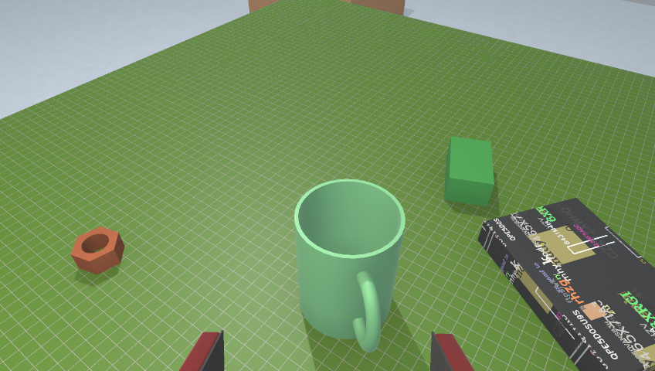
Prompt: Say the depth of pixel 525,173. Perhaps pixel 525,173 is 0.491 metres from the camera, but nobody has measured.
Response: 0.53 metres

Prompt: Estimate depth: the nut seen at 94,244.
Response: 0.43 metres

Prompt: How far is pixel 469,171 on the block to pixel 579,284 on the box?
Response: 0.157 metres

